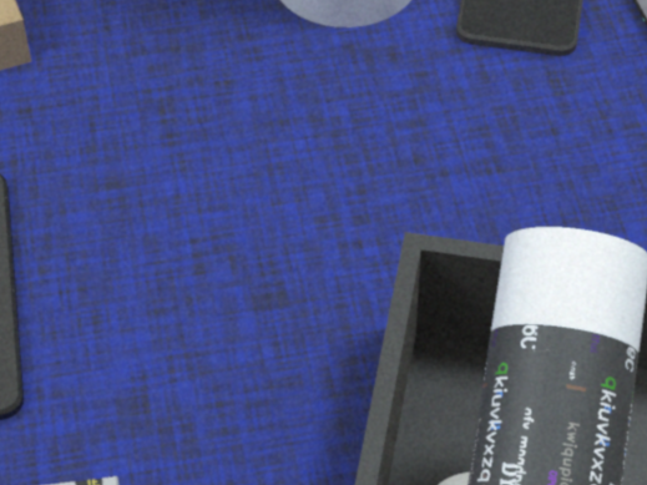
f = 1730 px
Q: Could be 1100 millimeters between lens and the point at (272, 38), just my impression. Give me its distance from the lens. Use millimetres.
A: 988 millimeters
